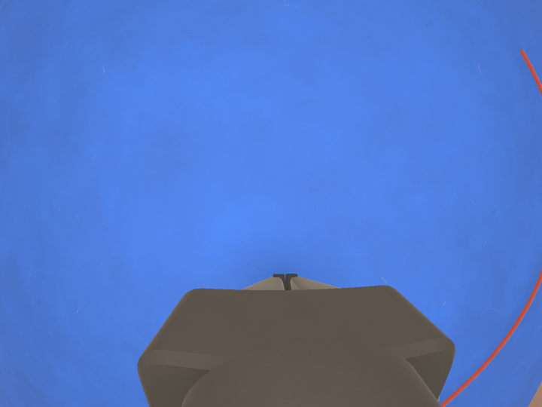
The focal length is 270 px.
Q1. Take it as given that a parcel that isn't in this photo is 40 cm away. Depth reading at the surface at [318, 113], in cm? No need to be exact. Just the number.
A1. 16

